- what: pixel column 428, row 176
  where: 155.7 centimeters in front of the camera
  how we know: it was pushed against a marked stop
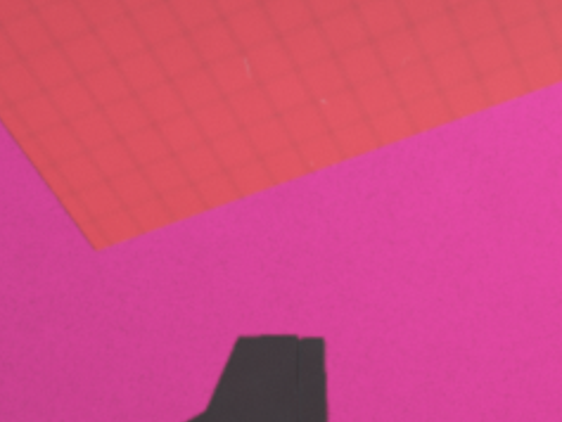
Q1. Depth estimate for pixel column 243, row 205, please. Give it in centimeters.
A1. 160.4

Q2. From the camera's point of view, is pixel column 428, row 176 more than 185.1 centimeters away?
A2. No.

